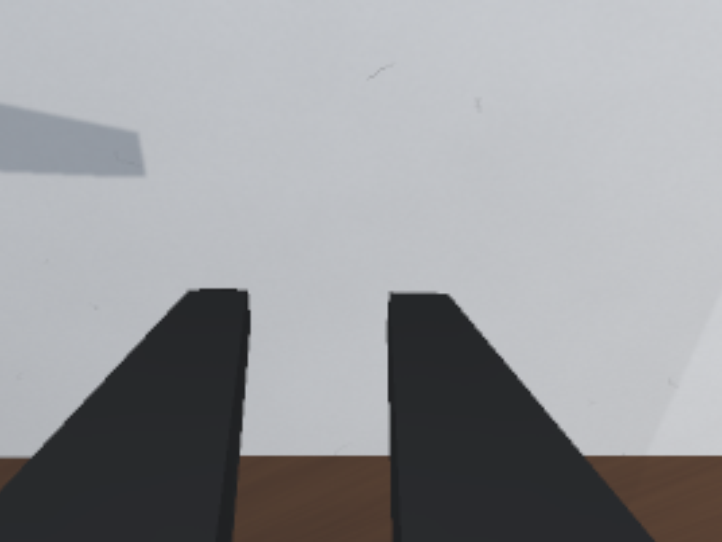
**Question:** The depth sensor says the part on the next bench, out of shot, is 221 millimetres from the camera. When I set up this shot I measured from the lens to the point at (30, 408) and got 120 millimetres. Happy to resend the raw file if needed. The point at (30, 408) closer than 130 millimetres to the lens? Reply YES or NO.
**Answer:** YES

